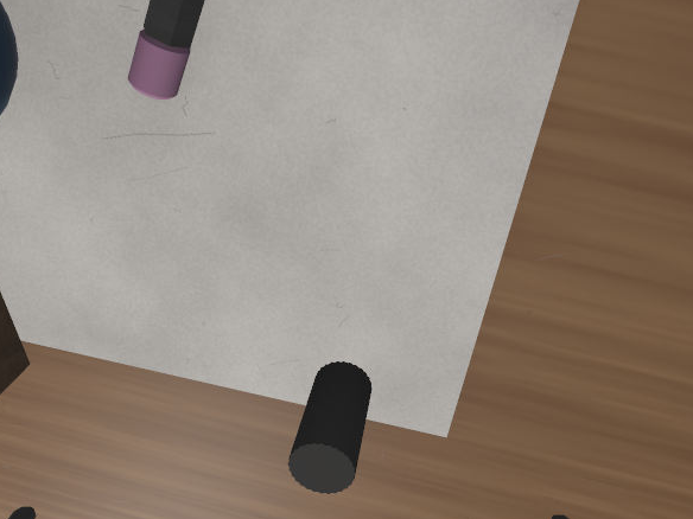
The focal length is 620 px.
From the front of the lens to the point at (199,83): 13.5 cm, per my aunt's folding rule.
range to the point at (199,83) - 13.5 cm.
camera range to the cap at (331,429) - 14.2 cm.
